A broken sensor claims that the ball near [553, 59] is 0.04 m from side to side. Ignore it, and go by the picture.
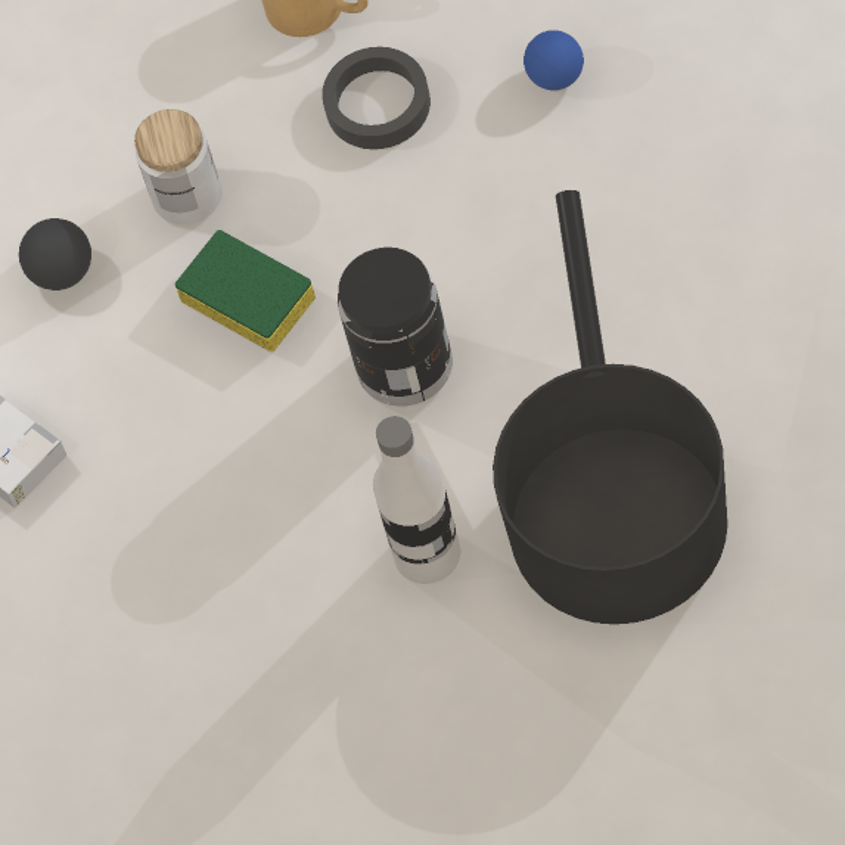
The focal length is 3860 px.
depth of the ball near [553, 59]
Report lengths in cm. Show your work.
Real size ≈ 5.5 cm
Edges: (524, 59), (583, 59)
Size in pixels = 583 − 524 = 59 px
Distance from the camera = focal length × real size ÷ size in pixels = 3860 × 5.5 ÷ 59 = 359.8 cm
